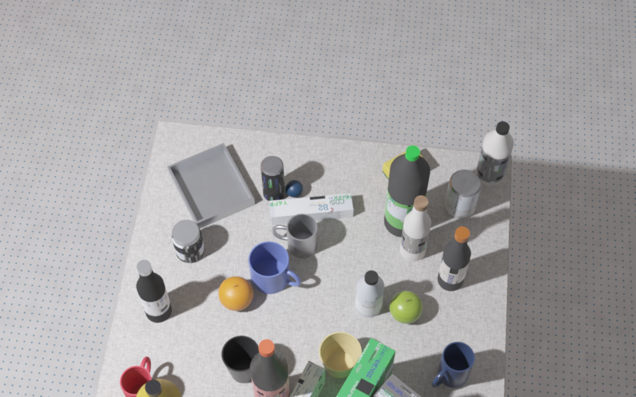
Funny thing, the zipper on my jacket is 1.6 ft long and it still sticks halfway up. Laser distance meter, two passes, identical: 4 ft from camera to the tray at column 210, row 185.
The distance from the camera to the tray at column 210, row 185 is 4 ft.
